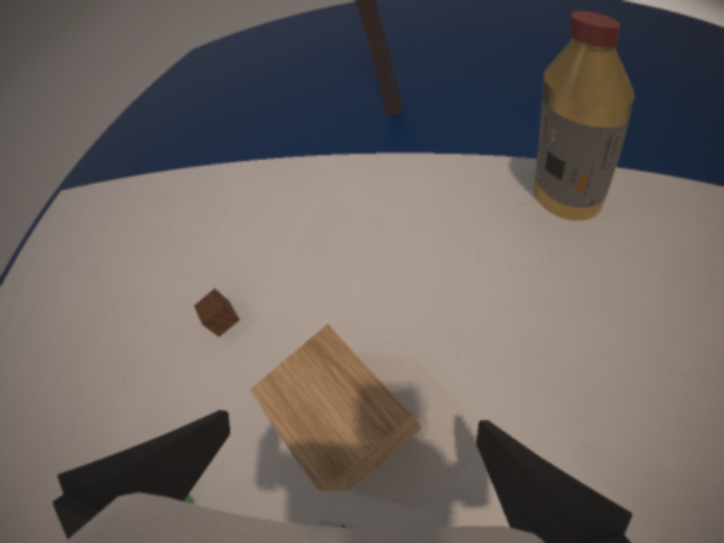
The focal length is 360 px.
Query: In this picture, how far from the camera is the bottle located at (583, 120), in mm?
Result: 172 millimeters
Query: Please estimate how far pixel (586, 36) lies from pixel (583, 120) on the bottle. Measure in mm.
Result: 52 millimeters
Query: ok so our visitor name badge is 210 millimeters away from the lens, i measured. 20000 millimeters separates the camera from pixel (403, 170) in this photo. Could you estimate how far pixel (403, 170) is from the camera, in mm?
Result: 20000 millimeters can't be right. It looks like about 317 millimeters.
